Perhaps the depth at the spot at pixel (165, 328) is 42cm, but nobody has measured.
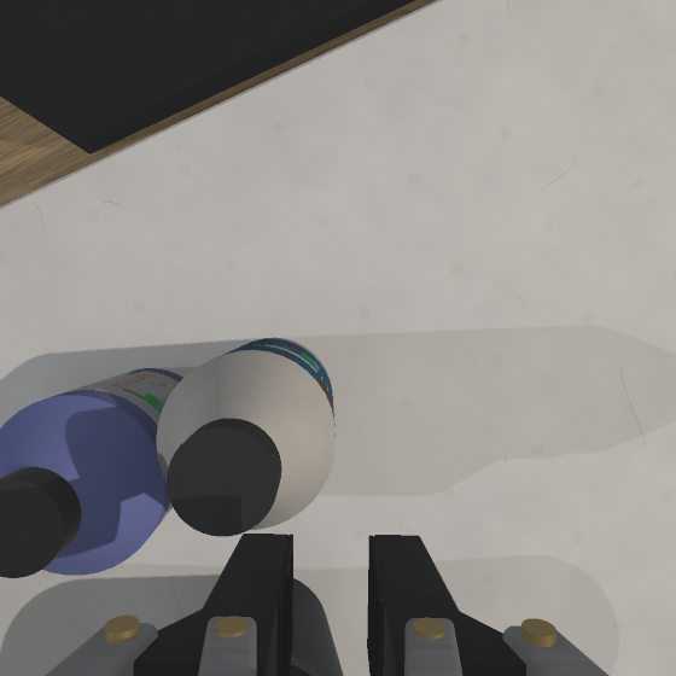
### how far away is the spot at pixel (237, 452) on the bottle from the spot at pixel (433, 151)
21cm

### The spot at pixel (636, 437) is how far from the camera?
32cm

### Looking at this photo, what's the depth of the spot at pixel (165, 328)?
31cm

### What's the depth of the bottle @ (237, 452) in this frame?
16cm

